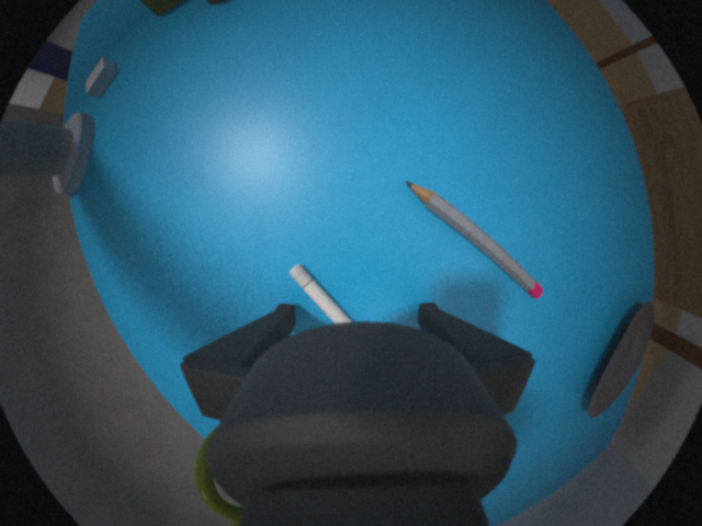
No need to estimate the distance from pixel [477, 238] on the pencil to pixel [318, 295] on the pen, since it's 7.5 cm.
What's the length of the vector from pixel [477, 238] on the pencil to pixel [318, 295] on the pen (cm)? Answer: 7.5 cm
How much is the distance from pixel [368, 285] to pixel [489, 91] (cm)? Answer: 12.3 cm
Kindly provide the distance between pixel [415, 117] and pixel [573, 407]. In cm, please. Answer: 29.3 cm
